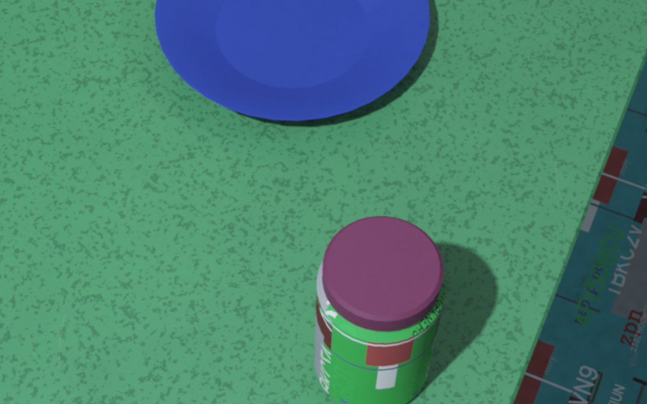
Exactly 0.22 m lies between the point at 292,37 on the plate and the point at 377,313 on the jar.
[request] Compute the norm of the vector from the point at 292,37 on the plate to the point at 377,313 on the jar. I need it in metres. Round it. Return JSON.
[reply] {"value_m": 0.22}
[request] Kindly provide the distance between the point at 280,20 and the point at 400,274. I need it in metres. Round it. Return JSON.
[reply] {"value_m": 0.22}
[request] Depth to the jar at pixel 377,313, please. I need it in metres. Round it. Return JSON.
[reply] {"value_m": 0.45}
